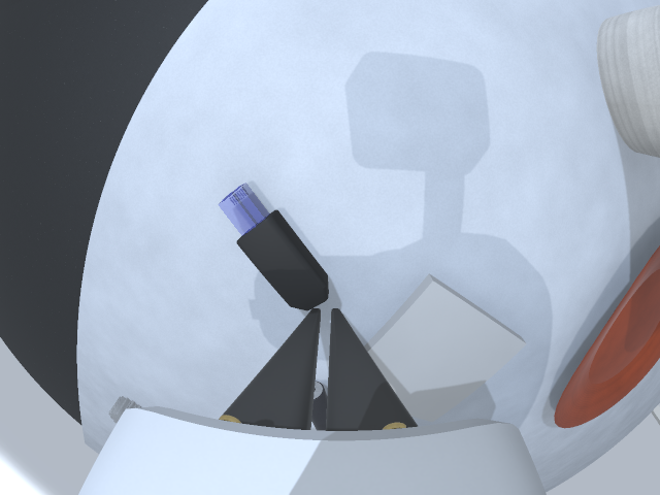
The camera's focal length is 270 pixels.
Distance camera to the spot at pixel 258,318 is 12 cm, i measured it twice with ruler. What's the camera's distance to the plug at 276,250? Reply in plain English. Seen from the camera, the plug at 276,250 lies at a depth of 9.3 cm.
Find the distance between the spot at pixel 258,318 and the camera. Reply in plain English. Seen from the camera, the spot at pixel 258,318 lies at a depth of 12 cm.
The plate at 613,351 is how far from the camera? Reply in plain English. The distance from the camera to the plate at 613,351 is 12.1 cm.
